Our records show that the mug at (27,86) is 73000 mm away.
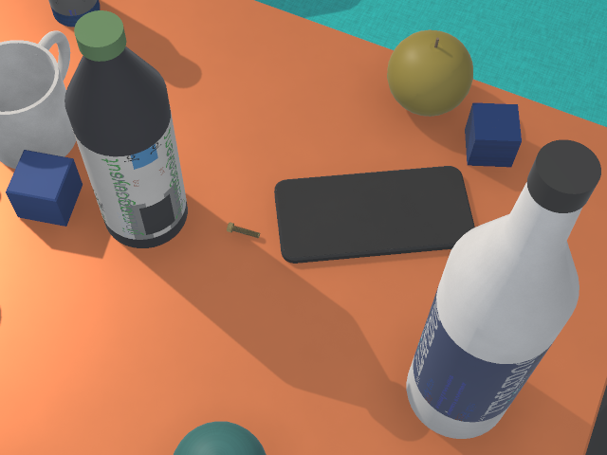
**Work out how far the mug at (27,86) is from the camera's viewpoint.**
It looks closer to 777 mm, so I'd double-check that 73000 mm.

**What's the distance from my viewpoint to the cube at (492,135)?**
I'd say 742 mm.

